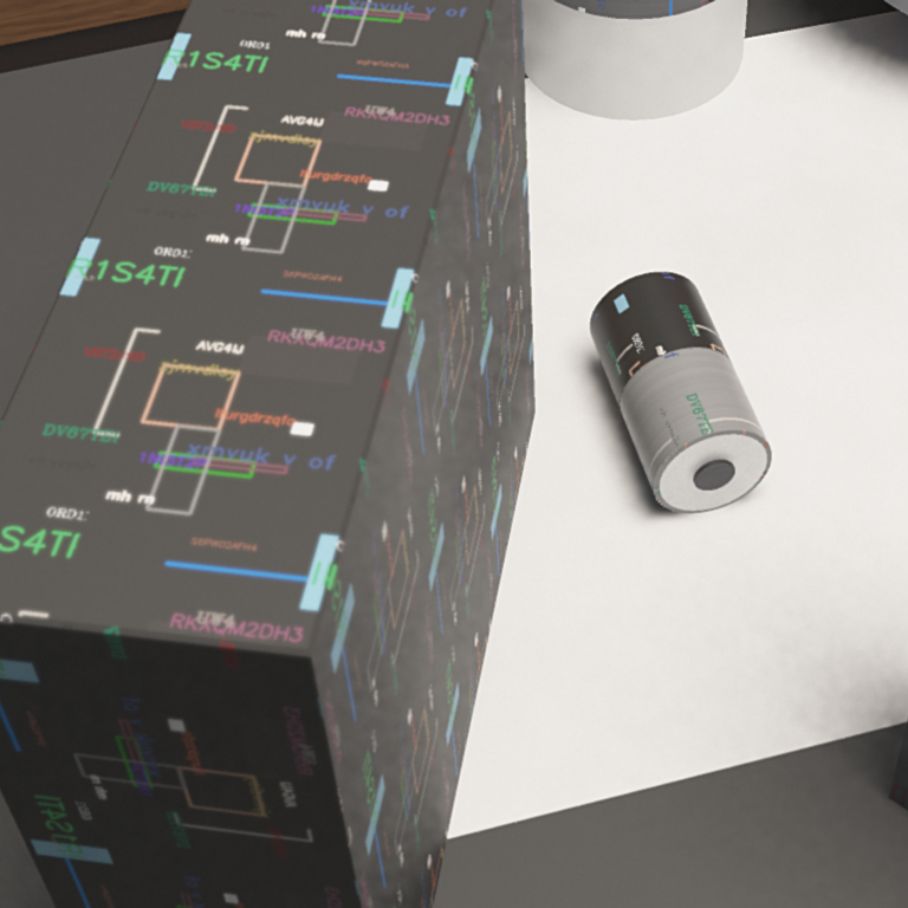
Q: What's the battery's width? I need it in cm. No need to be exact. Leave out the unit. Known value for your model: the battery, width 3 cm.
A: 3
